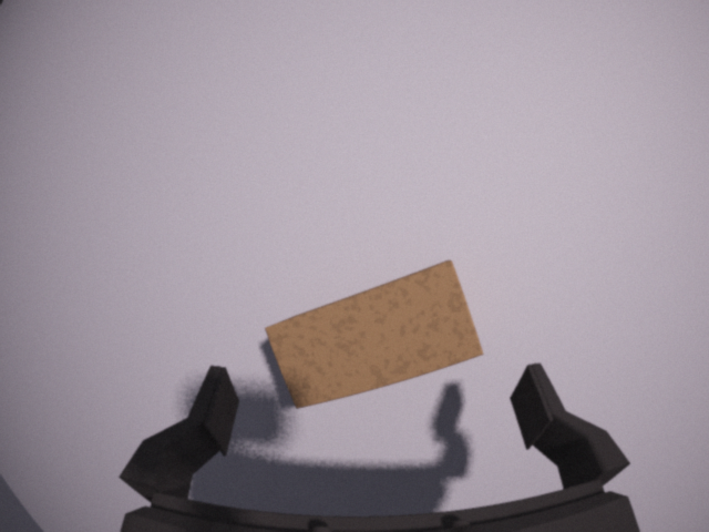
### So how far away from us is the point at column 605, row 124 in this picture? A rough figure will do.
6 inches.

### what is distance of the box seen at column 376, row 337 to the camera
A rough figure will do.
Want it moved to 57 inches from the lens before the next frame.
5 inches.

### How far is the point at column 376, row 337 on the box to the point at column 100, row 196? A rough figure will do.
9 inches.

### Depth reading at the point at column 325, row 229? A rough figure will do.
7 inches.

